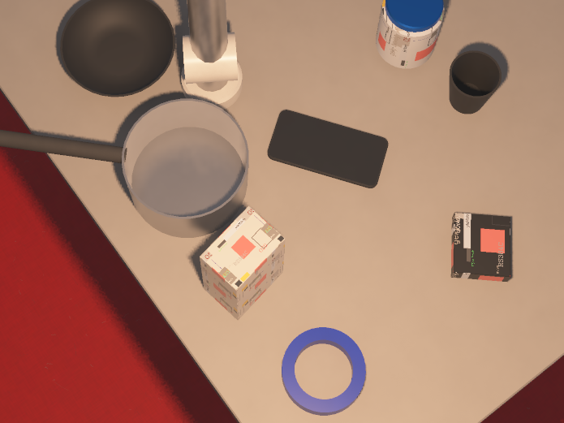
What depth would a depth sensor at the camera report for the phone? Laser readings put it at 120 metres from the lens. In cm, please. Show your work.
120 metres can't be right, so I'll go by the picture.
True size ≈ 16.0 cm
Opposite edges: (273, 132), (382, 164)
Size in pixels = √((382 - 273)² + (164 - 132)²) = 114 px
Focal length ≈ 1310 px
Depth = focal length · true size / size in pixels = 1310 · 16.0 / 114 = 183.9 cm
